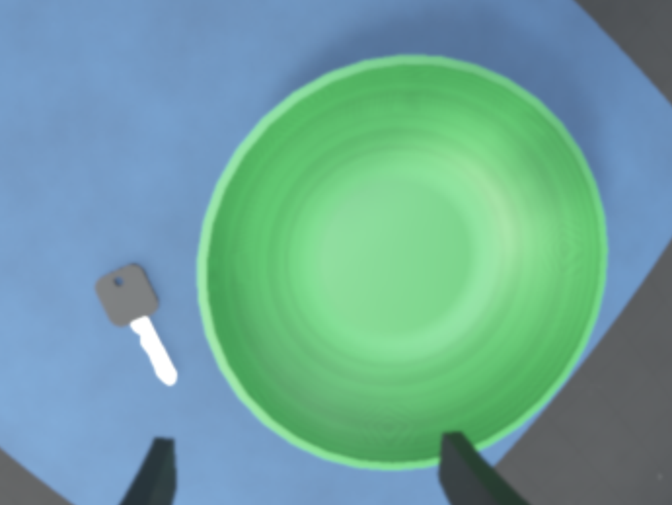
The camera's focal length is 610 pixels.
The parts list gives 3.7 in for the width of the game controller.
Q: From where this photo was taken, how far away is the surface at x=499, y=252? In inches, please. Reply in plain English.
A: Approximately 9.8 in.
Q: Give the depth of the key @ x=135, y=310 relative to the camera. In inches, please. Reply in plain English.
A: The camera is 9.4 in from the key @ x=135, y=310.
